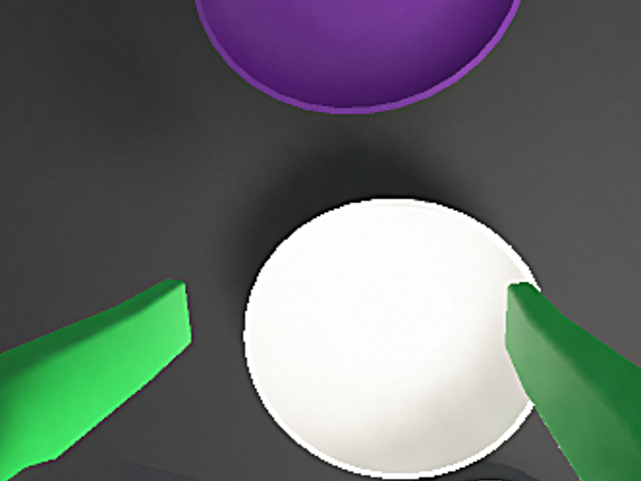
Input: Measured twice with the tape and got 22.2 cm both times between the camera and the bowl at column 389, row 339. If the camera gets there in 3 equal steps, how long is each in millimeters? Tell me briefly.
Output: Going by the figure you gave, it's 74 millimetres.
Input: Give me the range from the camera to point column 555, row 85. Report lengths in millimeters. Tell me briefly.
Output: The camera is 189 millimetres from point column 555, row 85.
